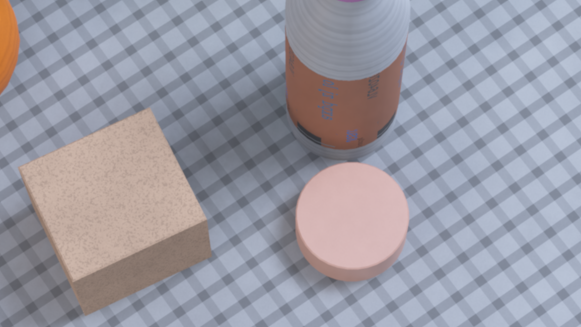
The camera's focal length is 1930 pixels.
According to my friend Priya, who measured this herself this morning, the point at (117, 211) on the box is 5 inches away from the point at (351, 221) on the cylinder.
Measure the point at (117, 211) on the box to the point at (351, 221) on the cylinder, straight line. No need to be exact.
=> 5 inches
